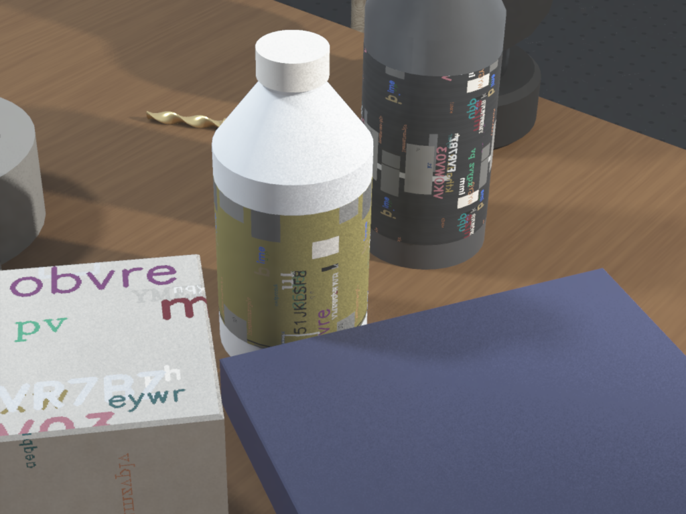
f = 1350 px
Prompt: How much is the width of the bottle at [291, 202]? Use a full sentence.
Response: The physical width of the bottle at [291, 202] comes out to 0.067 metres.

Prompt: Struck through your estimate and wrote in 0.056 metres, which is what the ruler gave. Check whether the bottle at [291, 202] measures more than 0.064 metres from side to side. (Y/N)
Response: N

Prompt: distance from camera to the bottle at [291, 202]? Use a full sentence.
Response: The camera is separated from the bottle at [291, 202] by 0.458 metres.

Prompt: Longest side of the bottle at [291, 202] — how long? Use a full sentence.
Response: Along its longest axis, the bottle at [291, 202] measures 0.112 metres.

